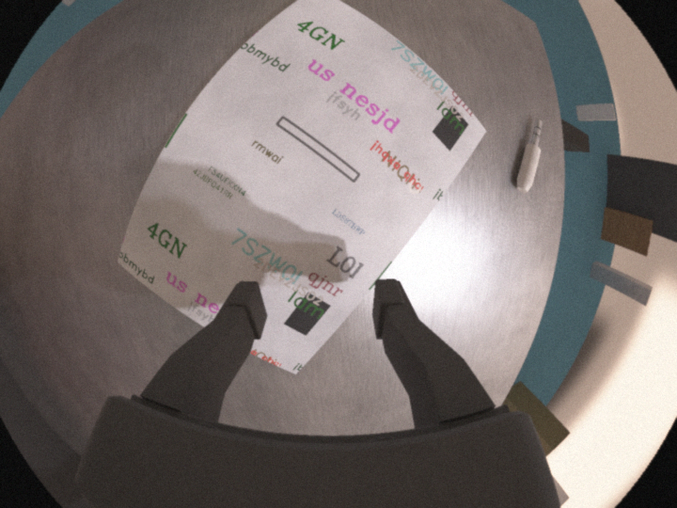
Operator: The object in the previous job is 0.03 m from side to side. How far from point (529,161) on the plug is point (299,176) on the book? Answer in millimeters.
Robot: 167mm.
